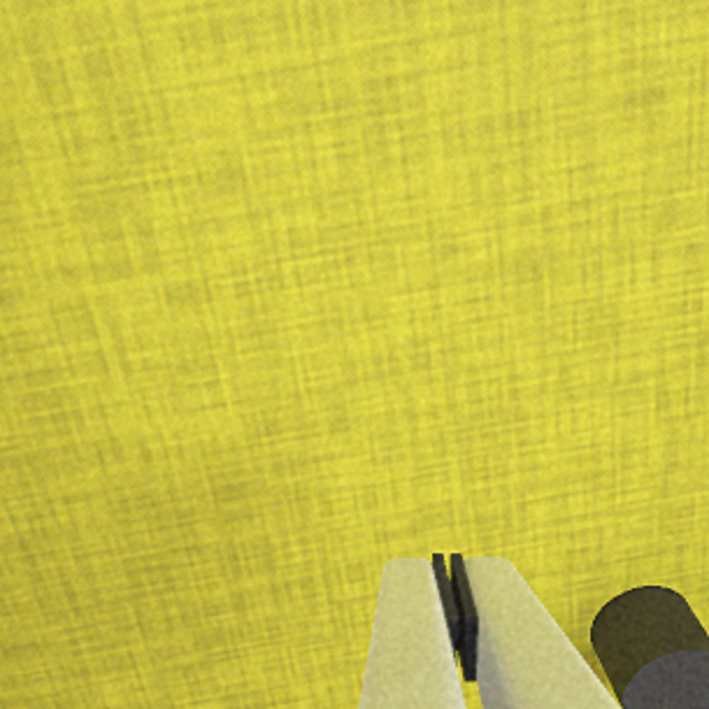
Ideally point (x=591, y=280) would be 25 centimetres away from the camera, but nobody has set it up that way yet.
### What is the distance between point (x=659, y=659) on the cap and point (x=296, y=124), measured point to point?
It's about 17 centimetres.

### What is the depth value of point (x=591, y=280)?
It's roughly 22.7 centimetres from the lens.

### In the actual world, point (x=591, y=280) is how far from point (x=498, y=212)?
3 centimetres or so.

